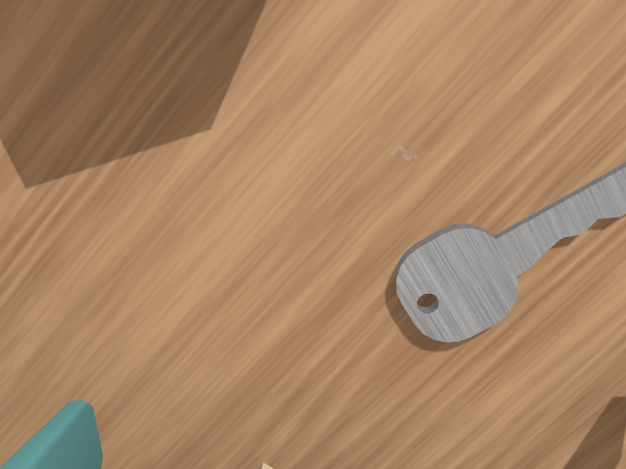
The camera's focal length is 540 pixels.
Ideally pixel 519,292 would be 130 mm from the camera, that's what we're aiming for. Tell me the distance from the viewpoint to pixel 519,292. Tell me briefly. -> Close to 98 mm.
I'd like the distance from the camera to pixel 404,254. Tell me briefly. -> About 96 mm from the camera.
